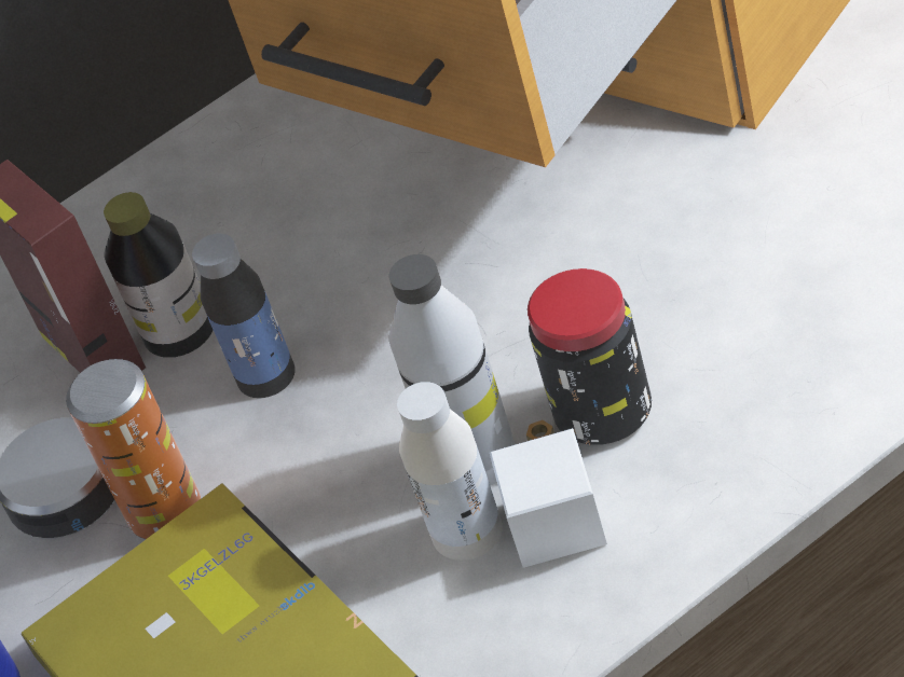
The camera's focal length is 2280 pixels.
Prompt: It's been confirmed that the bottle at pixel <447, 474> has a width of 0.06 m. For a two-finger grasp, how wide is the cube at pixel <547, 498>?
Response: 0.07 m.

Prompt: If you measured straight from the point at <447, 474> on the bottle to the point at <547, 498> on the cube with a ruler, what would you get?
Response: 0.09 m.

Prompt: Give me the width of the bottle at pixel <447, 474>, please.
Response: 0.06 m.

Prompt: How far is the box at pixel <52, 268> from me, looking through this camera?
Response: 2.06 m.

